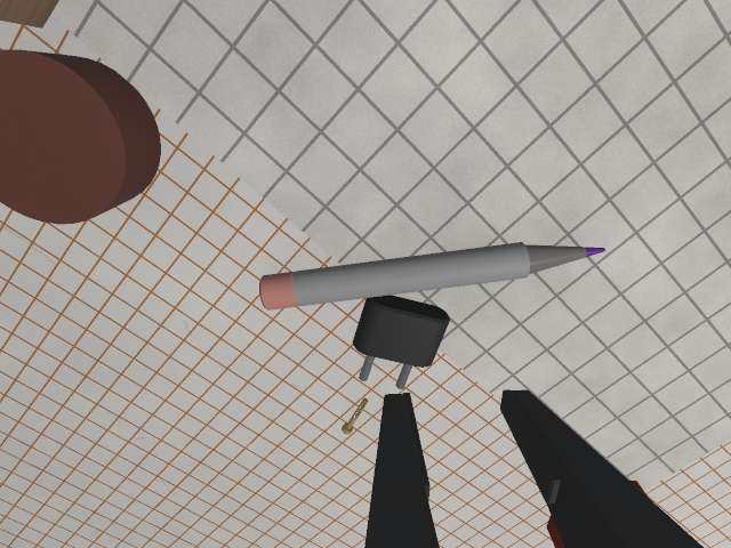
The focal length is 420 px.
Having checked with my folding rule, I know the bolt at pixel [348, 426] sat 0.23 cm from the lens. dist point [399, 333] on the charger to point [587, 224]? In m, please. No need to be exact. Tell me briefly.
I'd say 0.1 metres.

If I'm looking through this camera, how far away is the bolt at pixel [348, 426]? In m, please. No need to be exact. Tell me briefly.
It looks closer to 0.23 metres, so I'd double-check that 0.23 cm.

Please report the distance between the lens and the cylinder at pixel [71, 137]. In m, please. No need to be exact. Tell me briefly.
0.14 metres, roughly.

